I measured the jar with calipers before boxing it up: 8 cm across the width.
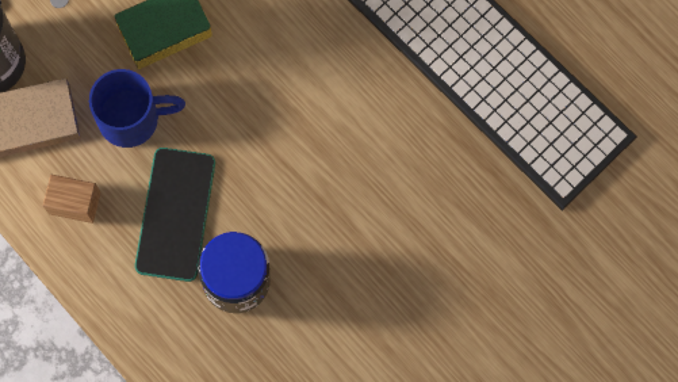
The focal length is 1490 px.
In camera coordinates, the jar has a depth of 166 cm.
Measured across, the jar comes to 8 cm.
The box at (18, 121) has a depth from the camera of 180 cm.
